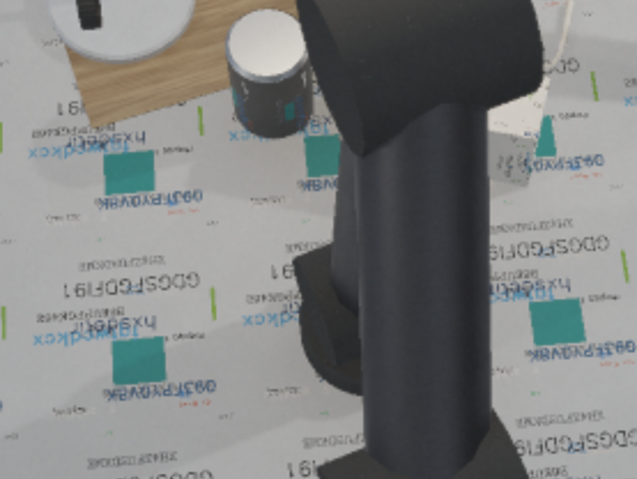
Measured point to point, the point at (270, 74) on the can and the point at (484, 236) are 55.6 cm apart.
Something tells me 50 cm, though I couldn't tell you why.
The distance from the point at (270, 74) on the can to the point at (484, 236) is 55.6 cm.
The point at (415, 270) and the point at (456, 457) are 10.9 cm apart.
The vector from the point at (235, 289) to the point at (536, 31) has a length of 64.6 cm.
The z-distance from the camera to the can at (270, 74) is 140.7 cm.
